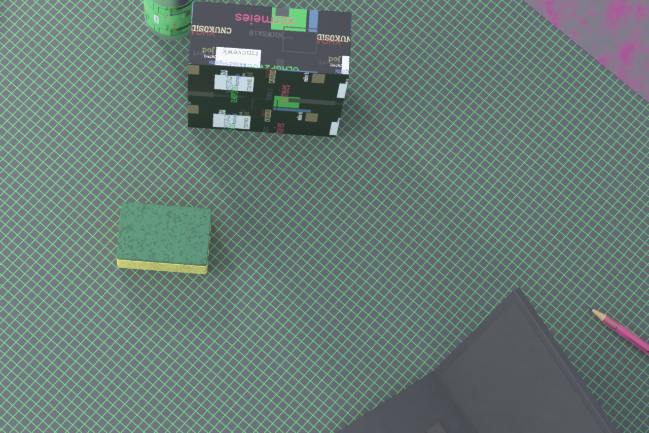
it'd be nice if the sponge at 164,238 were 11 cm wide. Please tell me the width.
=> Around 9 cm.
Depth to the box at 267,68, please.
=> Around 217 cm.
